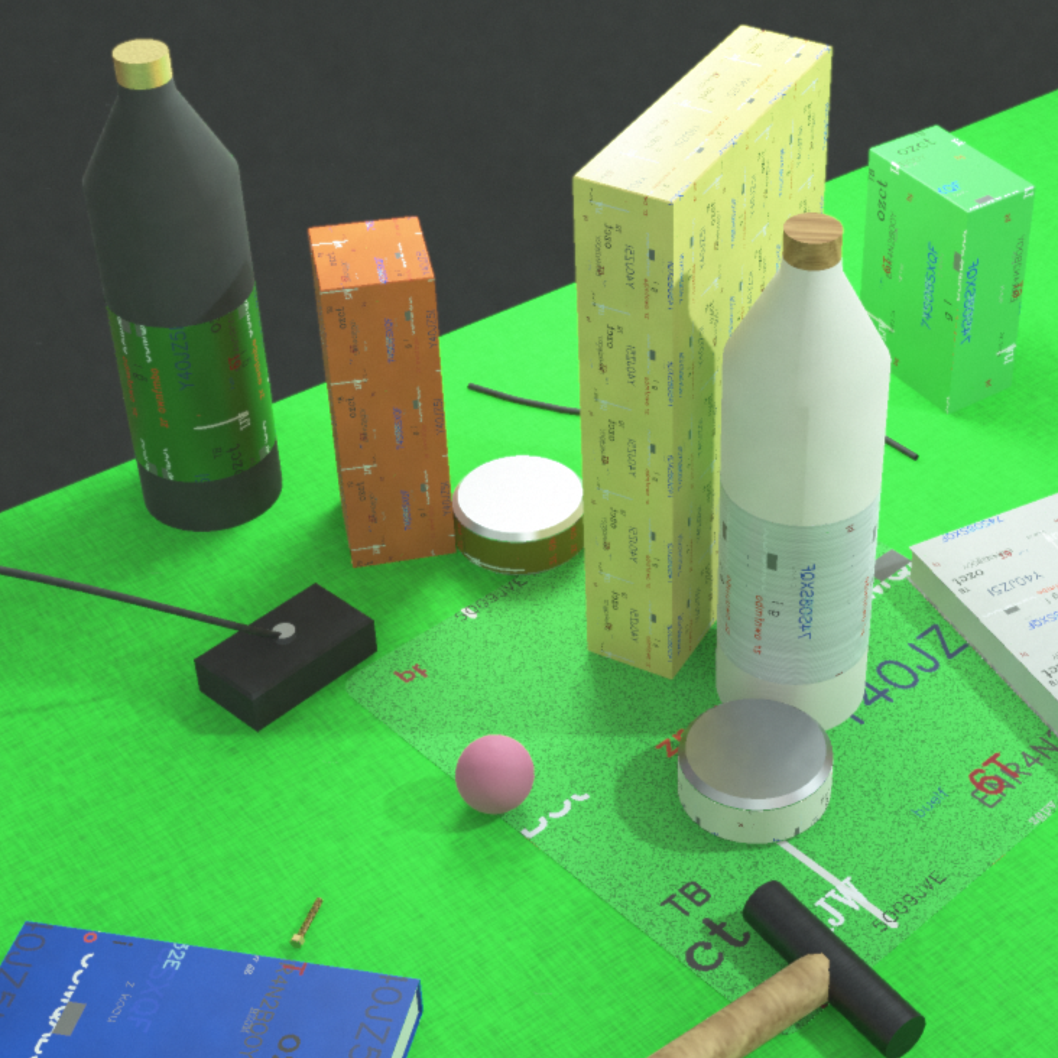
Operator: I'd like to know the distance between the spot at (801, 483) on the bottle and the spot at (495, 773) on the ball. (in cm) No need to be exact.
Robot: Between the spot at (801, 483) on the bottle and the spot at (495, 773) on the ball, the distance is 23 cm.
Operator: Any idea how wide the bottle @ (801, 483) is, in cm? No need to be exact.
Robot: Width-wise, the bottle @ (801, 483) comes in at 8 cm.
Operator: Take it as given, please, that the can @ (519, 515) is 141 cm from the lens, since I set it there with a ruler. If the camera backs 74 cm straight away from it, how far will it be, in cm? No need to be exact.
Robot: Going by the figure you gave, it's 215 cm.
